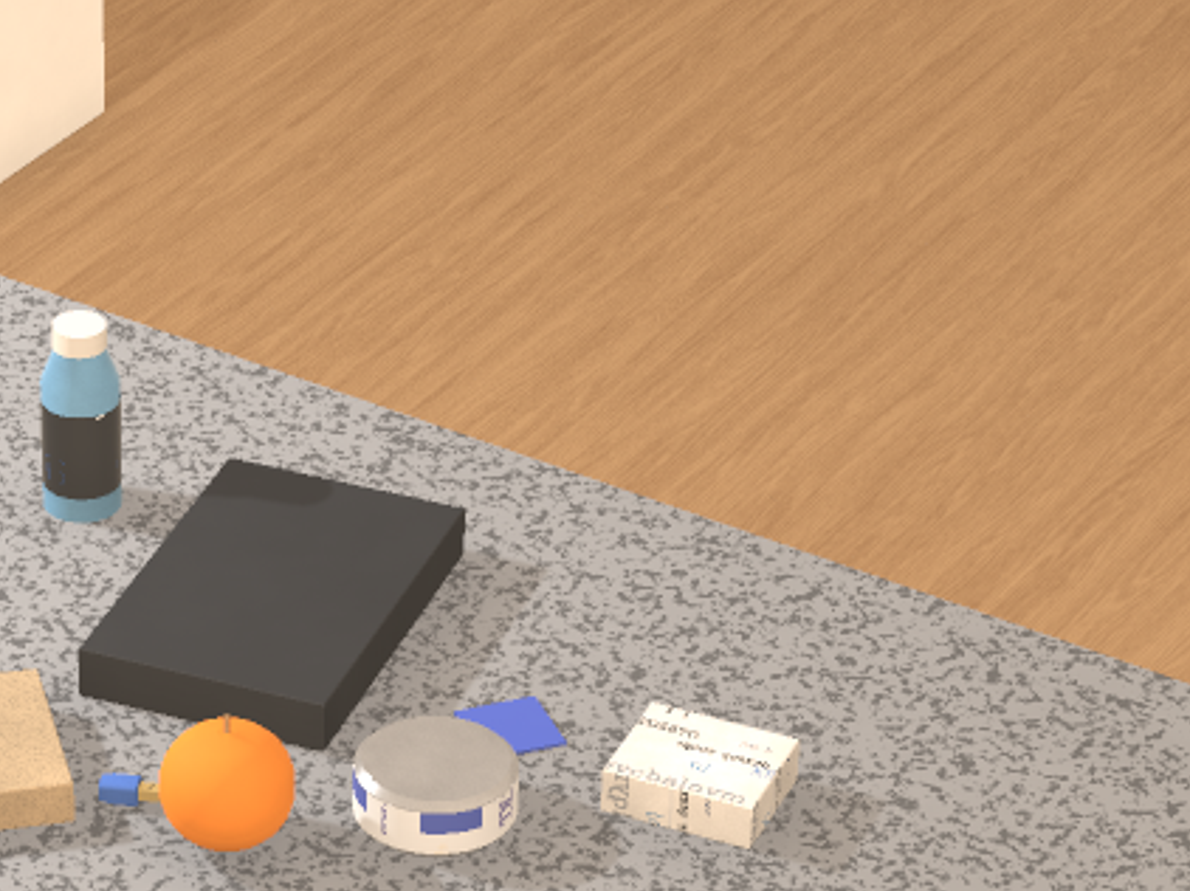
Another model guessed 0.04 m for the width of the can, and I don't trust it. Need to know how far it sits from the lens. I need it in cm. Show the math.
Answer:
True size ≈ 8.3 cm
Endpoints: (353, 786), (517, 786)
Size in the image = 517 - 353 = 164 px
Focal length ≈ 5370 px
Depth = focal length · true size / size in the image = 5370 · 8.3 / 164 = 271.8 cm
